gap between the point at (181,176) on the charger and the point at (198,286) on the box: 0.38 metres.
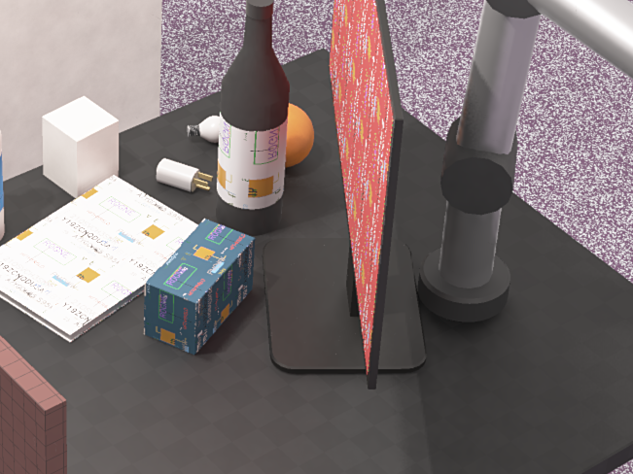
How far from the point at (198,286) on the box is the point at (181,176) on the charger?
0.38 metres

